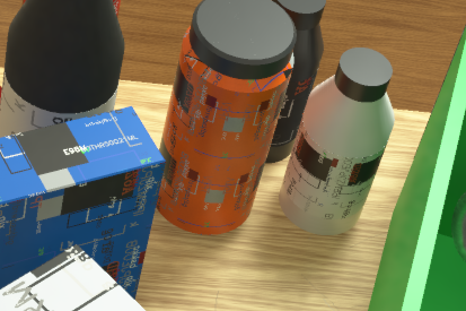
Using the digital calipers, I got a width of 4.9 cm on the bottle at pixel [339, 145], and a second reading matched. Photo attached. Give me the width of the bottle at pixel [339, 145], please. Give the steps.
Real span ≈ 4.9 cm (your figure)
No estimate is needed, so the answer is 4.9 cm.
